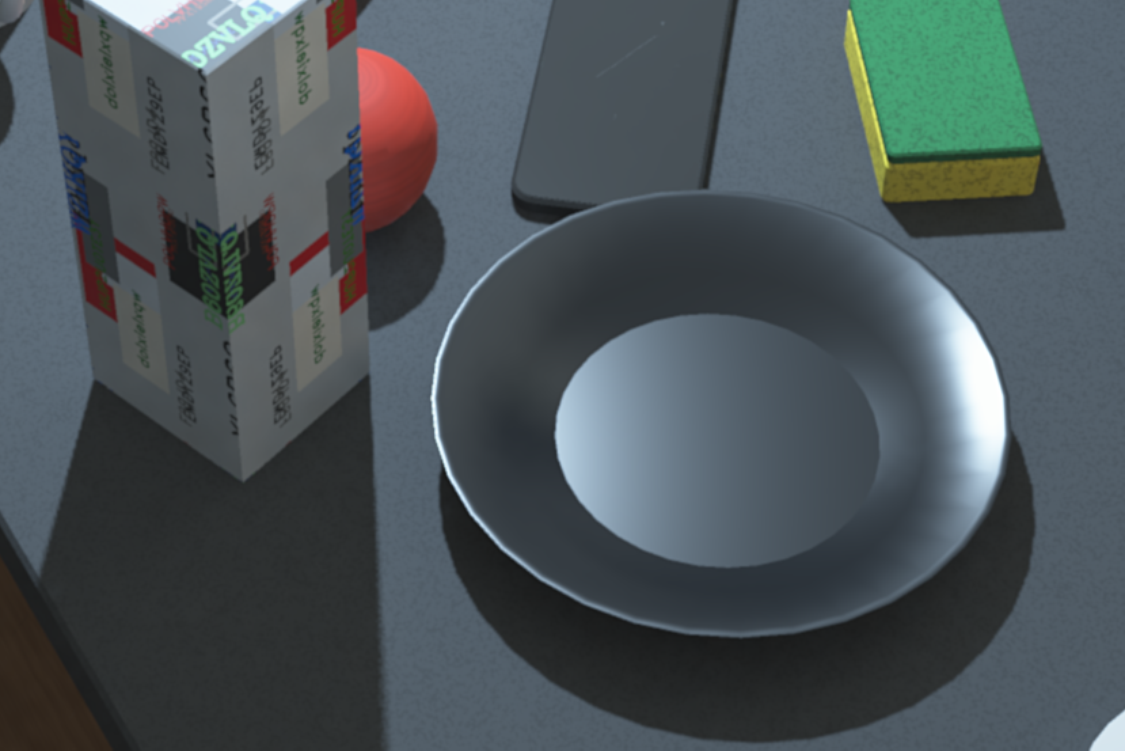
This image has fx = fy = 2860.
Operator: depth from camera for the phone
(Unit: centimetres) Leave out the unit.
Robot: 110.8
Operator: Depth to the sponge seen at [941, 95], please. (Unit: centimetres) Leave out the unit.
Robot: 107.8
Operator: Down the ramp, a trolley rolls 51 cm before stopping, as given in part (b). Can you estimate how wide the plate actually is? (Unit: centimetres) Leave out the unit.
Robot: 19.5
